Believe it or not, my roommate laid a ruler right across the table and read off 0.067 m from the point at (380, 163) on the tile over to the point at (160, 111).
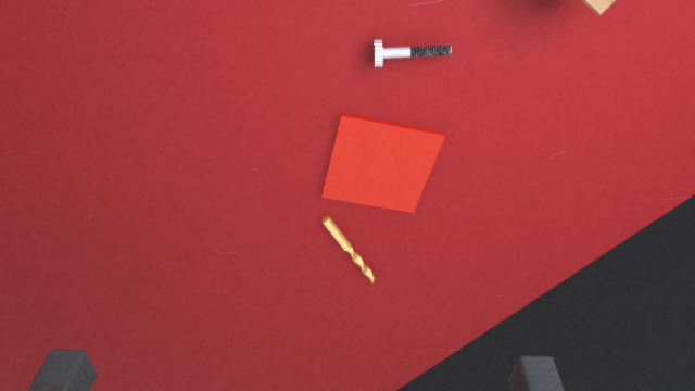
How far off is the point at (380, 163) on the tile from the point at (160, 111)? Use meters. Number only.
0.067
